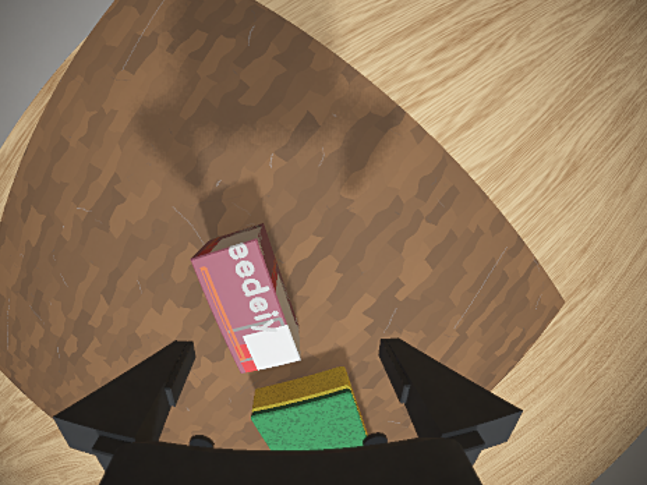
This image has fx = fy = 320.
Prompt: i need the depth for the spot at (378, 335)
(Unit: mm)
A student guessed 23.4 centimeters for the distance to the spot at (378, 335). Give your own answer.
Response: That's 206 millimeters.

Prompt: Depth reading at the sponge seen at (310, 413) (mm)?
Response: Close to 181 millimeters.

